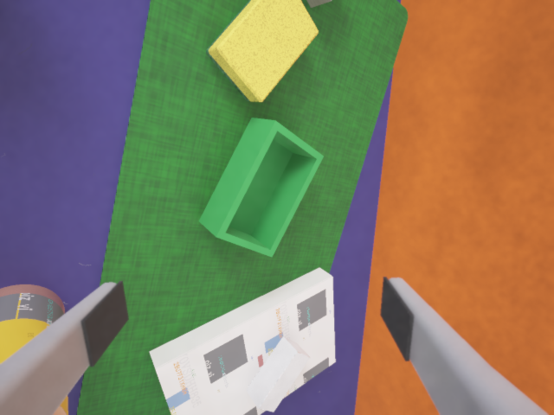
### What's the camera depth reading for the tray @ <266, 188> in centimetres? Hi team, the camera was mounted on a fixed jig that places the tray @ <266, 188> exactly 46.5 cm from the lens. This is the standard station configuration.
46.5 cm.

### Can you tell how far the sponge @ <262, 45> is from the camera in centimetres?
Approximately 36.4 cm.

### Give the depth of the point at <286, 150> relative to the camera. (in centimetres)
Approximately 46.6 cm.

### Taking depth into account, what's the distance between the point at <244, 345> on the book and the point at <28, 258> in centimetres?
Approximately 30.7 cm.

